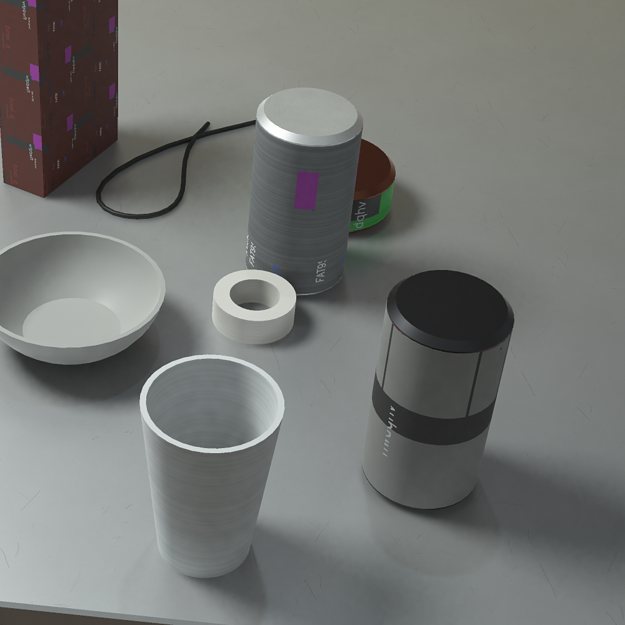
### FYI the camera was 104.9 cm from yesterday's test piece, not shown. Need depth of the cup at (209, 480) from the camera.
63.7 cm.

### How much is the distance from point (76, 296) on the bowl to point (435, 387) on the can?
27.6 cm.

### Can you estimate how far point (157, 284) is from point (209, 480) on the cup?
21.8 cm.

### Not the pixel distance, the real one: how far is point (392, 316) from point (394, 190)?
32.2 cm.

